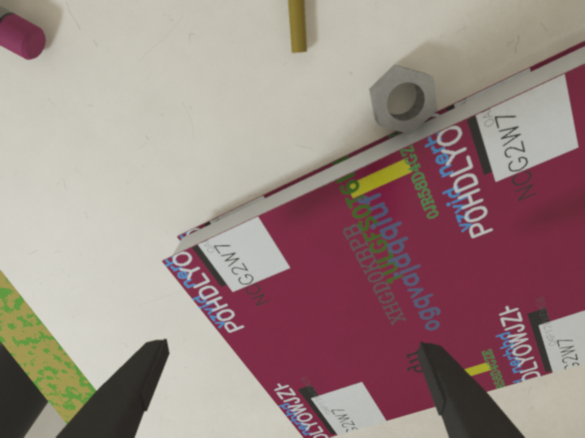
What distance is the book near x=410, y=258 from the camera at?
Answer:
139 mm
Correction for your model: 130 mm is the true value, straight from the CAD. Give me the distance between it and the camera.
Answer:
130 mm
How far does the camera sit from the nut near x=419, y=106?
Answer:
118 mm
